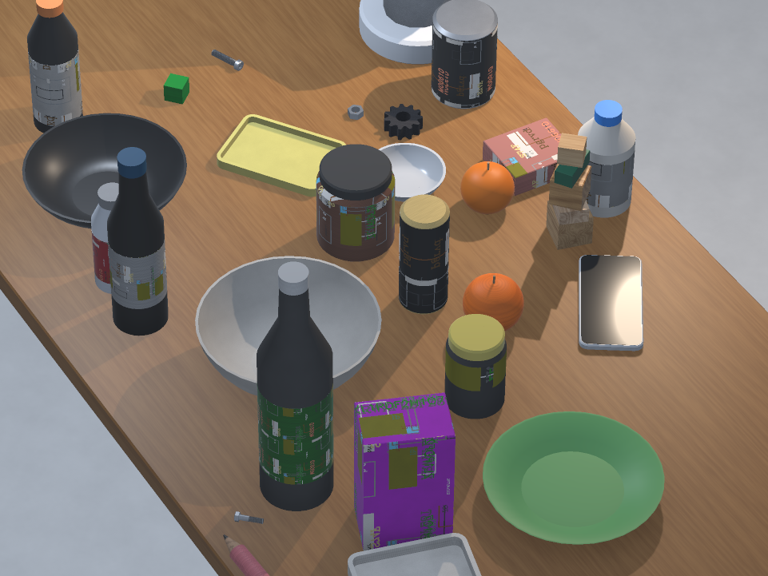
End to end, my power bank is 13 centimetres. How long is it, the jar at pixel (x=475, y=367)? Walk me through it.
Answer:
Depth ≈ 368.7 cm
Opposite edges: (474, 419), (477, 314)
Size in the image = √((477 - 474)² + (419 - 314)²) = 105 px
Focal length ≈ 3550 px
Physical size = depth · size in the image / focal length = 368.7 · 105 / 3550 = 10.9 cm
